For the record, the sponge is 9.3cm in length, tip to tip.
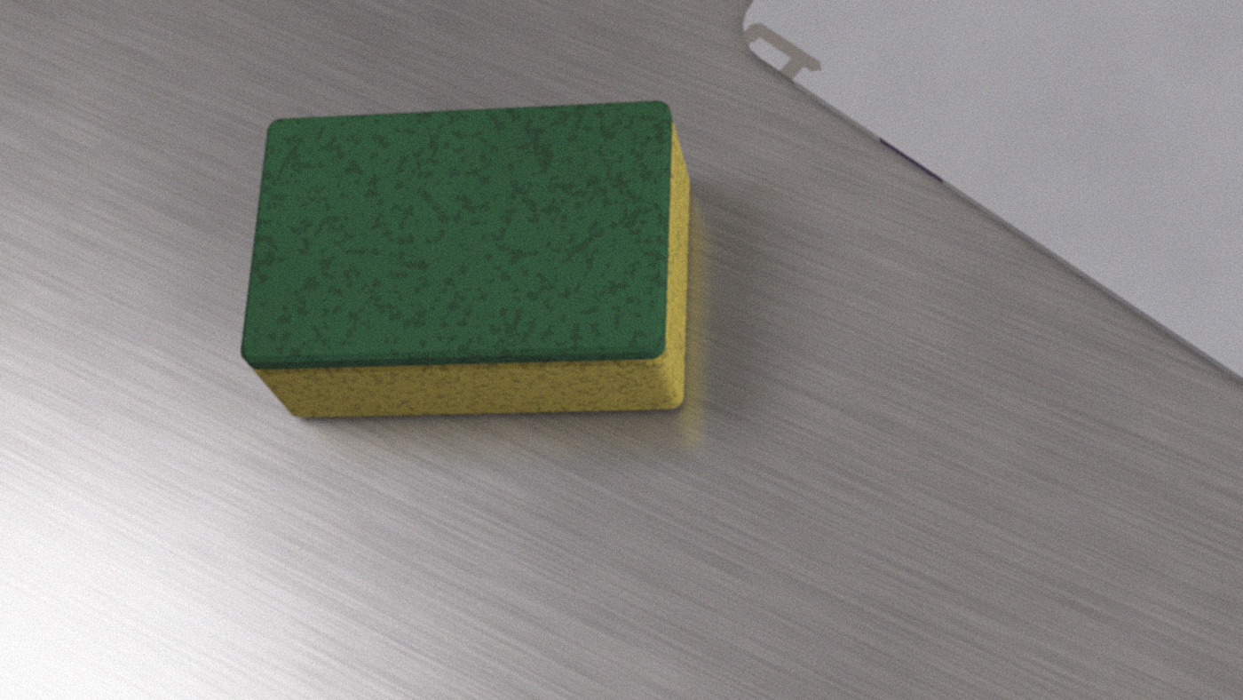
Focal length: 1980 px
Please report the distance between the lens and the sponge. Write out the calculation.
Real span ≈ 9.3 cm, as given
Endpoints: (250, 264), (686, 254)
Apparent span = √((686 − 250)² + (264 − 254)²) = 436 px
Distance from the camera = focal length × real span / apparent span = 1980 × 9.3 / 436 = 42.2 cm
